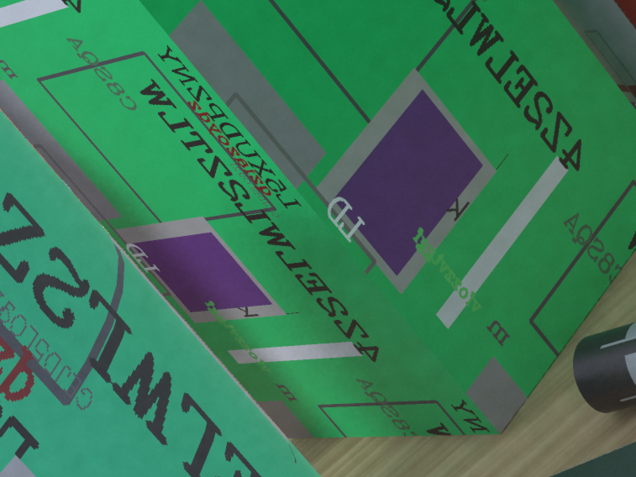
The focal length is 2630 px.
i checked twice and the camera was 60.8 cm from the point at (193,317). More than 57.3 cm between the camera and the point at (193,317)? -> yes
